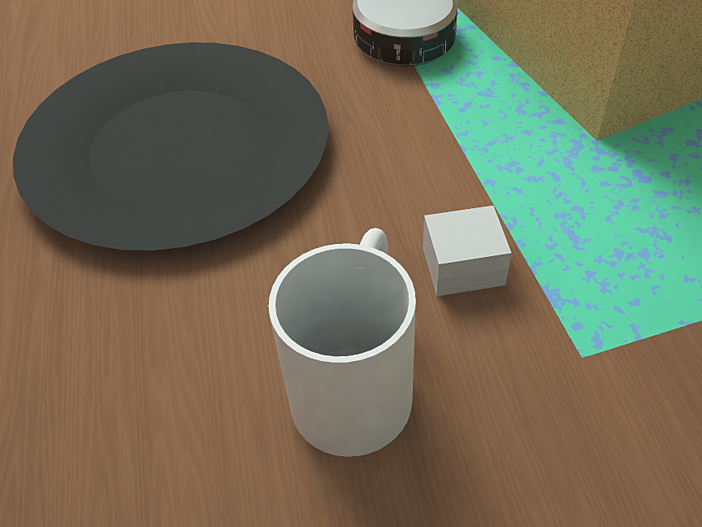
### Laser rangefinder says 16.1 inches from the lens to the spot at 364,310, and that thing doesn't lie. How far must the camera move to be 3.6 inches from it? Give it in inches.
12.5 inches

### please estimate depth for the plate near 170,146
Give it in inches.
21.9 inches

